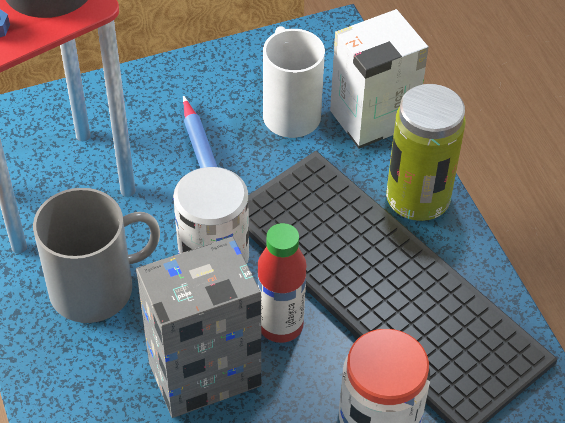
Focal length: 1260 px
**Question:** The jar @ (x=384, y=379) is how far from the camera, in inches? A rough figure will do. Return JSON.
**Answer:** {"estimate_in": 44}

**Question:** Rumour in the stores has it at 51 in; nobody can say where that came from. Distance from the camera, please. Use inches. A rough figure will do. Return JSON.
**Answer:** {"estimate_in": 44}

